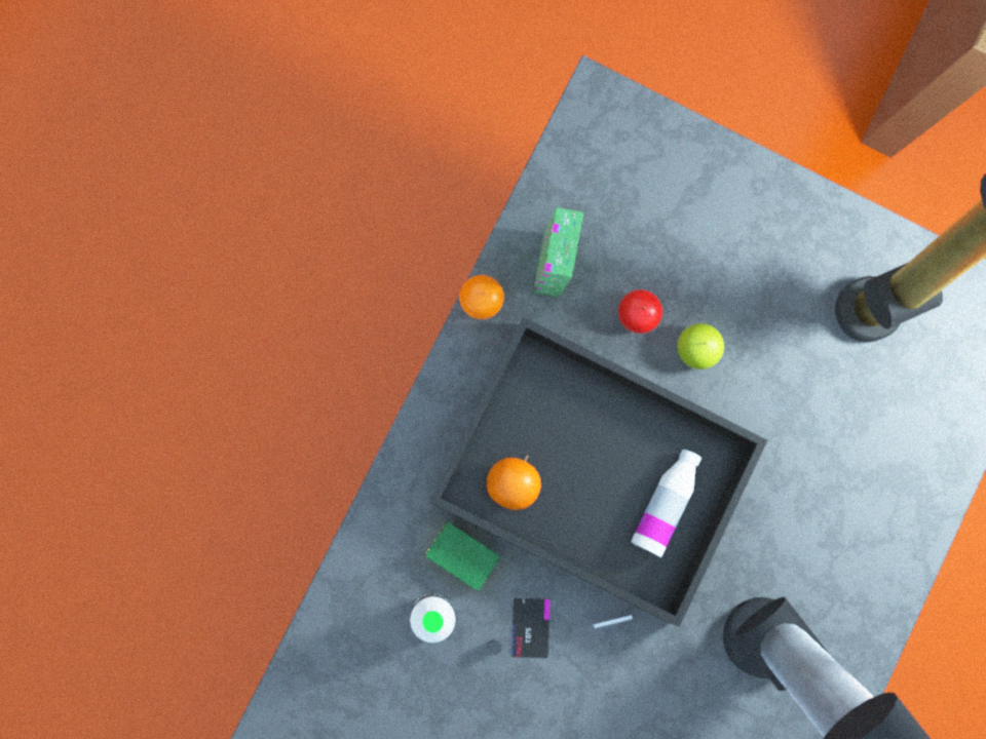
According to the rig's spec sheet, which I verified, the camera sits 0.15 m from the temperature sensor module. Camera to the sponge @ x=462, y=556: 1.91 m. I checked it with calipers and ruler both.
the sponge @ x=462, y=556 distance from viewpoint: 1.91 m
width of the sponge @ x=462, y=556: 0.05 m
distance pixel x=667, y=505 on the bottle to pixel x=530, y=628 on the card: 0.25 m
